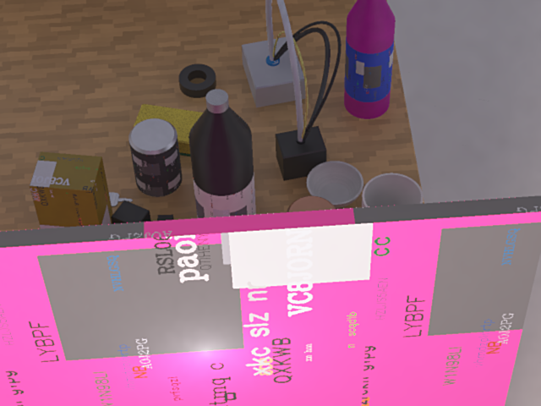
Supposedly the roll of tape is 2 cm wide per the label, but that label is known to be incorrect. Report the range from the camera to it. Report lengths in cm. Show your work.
Physical span ≈ 6.1 cm
Edges: (179, 80), (215, 80)
Apparent span = 215 - 179 = 36 px
Focal length ≈ 1270 px
Distance from the camera = focal length × physical span / apparent span = 1270 × 6.1 / 36 = 215.2 cm
